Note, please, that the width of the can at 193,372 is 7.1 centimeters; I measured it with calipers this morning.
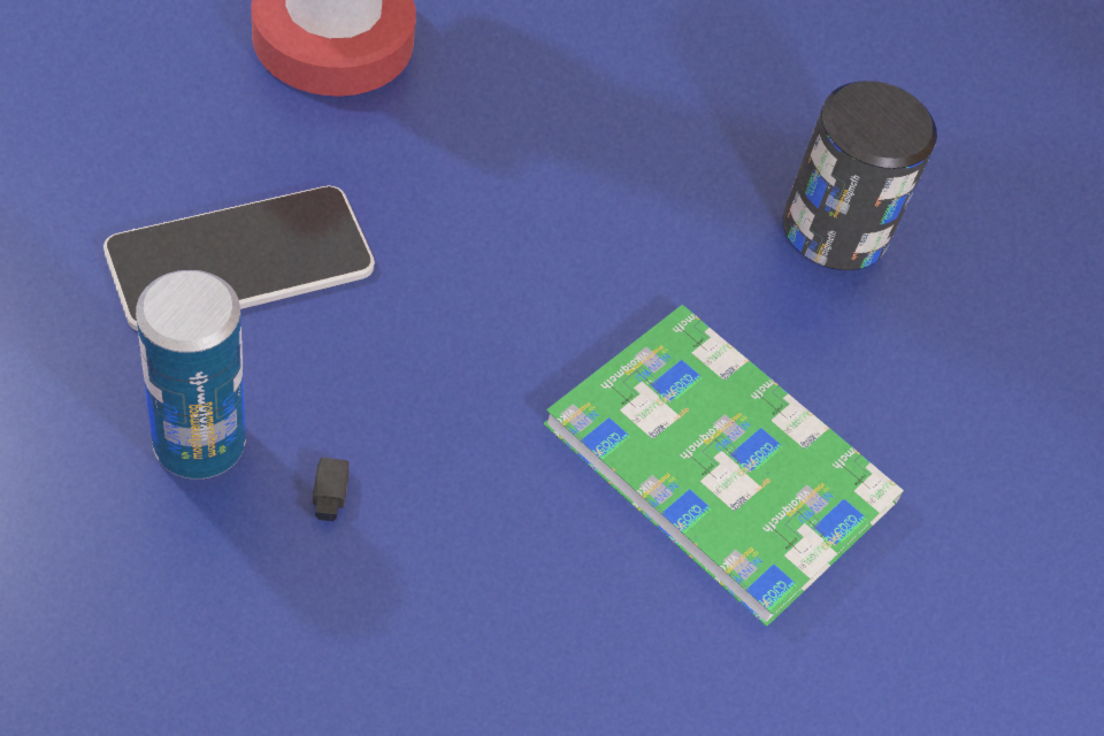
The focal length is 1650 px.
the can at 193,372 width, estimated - 7.1 centimeters
